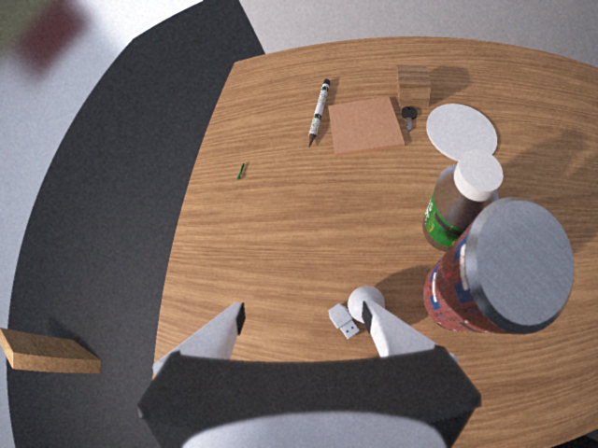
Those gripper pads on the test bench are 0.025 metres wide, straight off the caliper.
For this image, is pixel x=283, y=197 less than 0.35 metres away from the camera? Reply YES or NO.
YES.
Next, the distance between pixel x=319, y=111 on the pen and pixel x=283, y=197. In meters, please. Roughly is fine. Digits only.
0.12
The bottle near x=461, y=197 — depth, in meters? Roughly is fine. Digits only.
0.14
